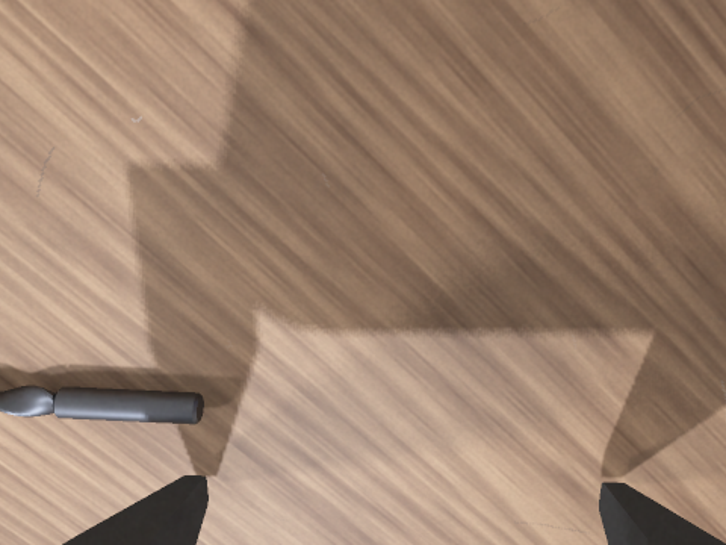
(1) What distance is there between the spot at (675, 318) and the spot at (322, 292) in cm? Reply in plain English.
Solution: Straight line: 7.2 centimeters.
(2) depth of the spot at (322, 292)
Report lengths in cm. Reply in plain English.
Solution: It's 13.1 centimeters away.
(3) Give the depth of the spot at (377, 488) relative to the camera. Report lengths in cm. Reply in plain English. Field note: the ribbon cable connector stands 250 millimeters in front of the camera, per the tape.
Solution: Approximately 14.6 centimeters.
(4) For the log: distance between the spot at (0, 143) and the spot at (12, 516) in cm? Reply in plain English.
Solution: It's about 8.6 centimeters.
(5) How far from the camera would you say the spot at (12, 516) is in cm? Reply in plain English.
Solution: 15.4 centimeters from the camera.
